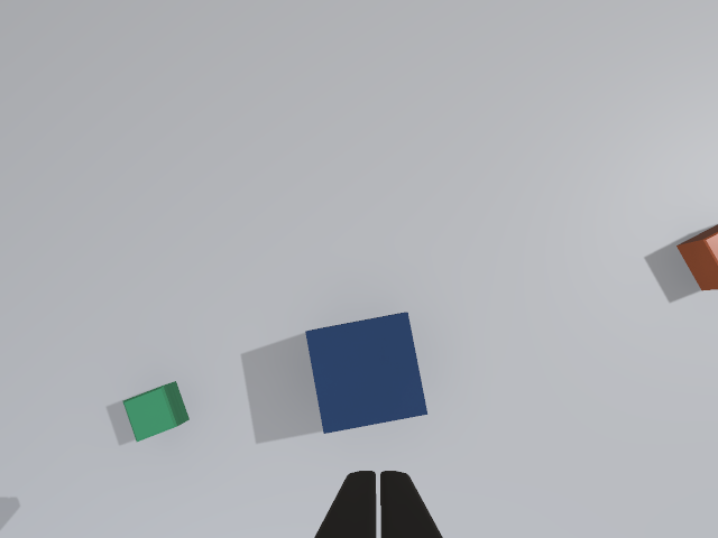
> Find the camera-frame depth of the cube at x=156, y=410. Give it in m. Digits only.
0.295
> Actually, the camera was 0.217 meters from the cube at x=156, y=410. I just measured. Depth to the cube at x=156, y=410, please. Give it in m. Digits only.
0.217
